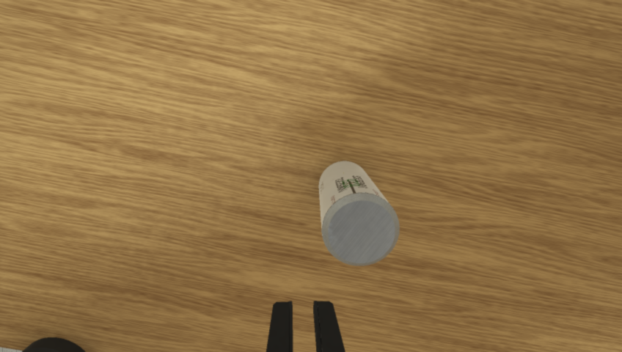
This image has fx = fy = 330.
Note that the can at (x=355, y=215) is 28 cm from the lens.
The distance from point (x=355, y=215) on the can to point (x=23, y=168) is 47 cm.
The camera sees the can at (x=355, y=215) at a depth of 28 cm.
